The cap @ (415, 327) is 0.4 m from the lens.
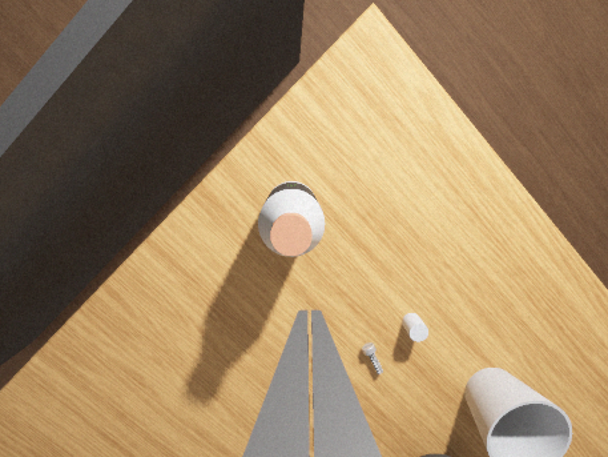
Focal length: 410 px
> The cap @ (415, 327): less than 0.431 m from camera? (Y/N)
Y
